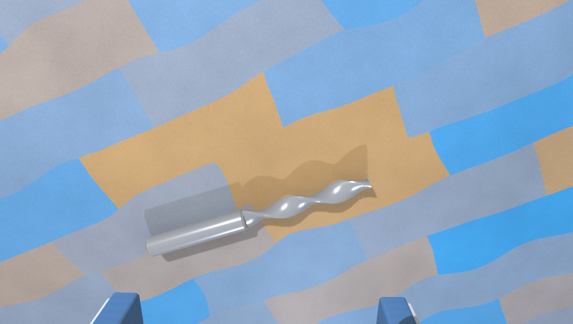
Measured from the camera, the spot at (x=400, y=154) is 17.3 cm away.
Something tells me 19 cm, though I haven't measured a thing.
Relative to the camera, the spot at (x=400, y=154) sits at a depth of 17.3 cm.
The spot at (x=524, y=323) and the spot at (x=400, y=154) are 14 cm apart.
